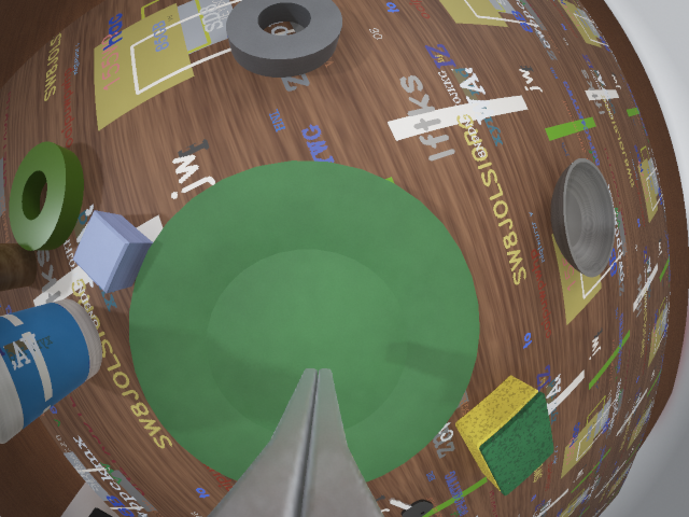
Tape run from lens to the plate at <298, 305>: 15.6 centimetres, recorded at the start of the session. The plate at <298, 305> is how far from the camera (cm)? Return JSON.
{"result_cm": 15.6}

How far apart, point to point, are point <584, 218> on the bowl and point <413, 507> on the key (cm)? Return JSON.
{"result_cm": 32}

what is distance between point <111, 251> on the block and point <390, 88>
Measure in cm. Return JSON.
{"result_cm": 19.6}

